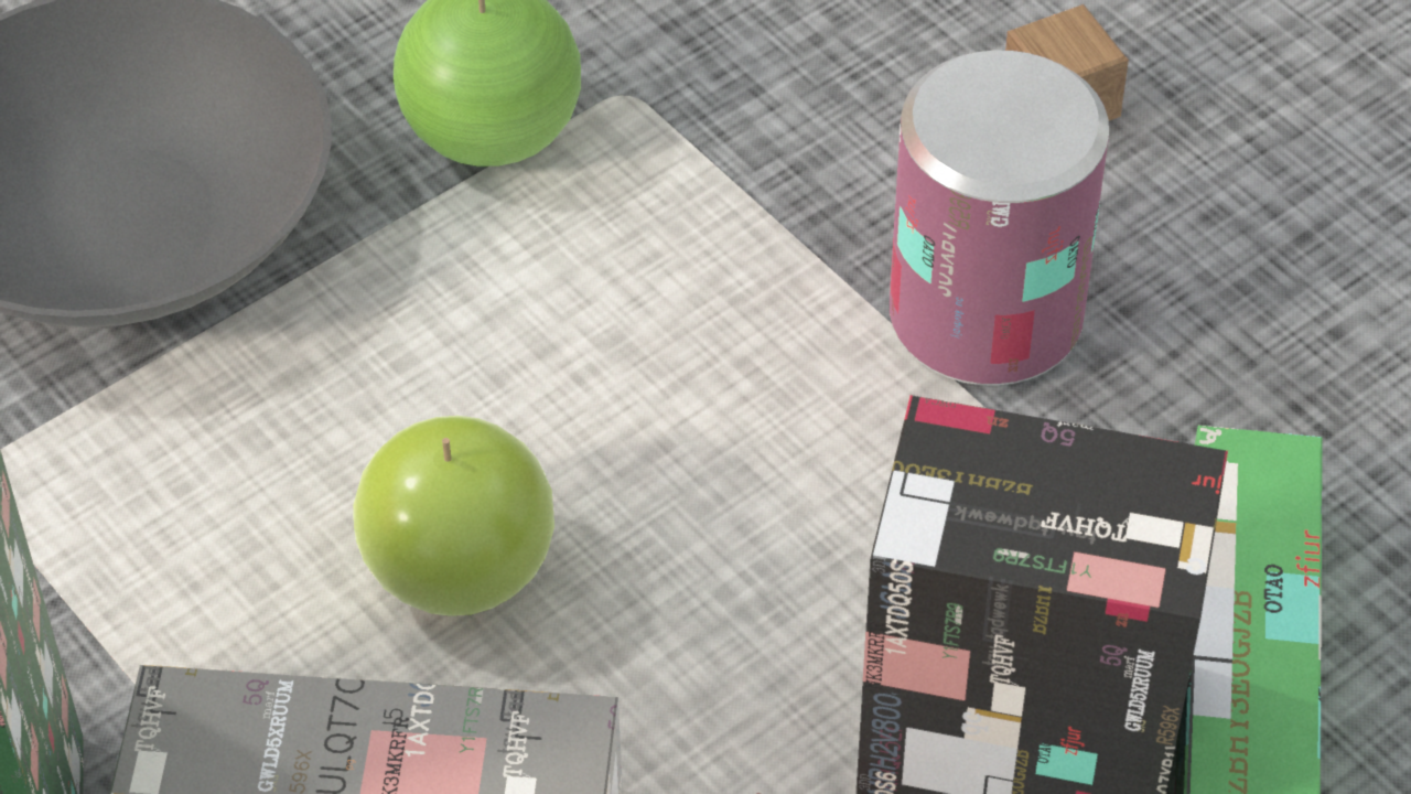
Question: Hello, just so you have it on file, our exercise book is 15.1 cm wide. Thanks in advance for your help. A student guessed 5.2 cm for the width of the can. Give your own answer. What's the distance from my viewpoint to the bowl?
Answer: Around 126.4 cm.

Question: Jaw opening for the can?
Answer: Around 7.2 cm.

